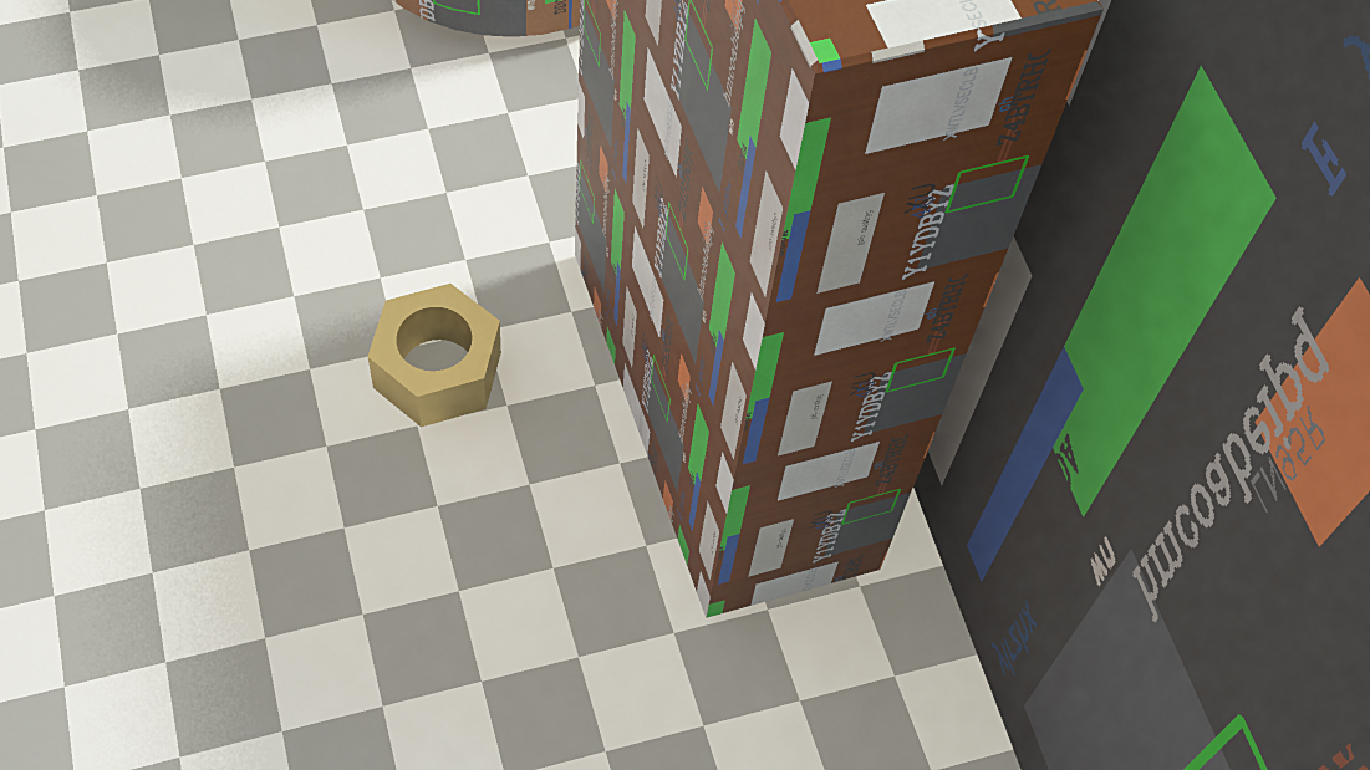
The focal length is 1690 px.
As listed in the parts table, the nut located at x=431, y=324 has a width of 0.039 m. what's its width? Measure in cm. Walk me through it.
True span: about 3.9 cm (from the question)
There's nothing to calculate: the width is 3.9 cm.
